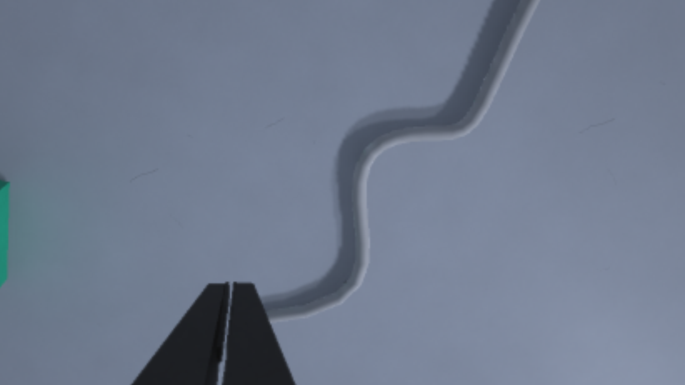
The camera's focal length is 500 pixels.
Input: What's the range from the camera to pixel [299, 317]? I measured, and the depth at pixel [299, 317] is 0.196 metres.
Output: The depth is 0.196 metres.
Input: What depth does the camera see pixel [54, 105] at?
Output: The camera is 0.155 metres from pixel [54, 105].
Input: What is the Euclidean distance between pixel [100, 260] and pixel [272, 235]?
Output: It comes to 0.066 metres.
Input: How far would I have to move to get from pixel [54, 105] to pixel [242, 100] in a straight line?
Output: It comes to 0.063 metres.
